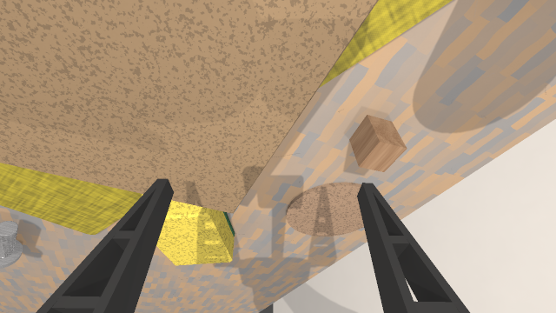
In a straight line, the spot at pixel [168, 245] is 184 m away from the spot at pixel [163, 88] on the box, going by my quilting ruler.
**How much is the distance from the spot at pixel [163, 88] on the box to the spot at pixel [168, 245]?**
It looks closer to 184 millimetres, so I'd double-check that 184 m.

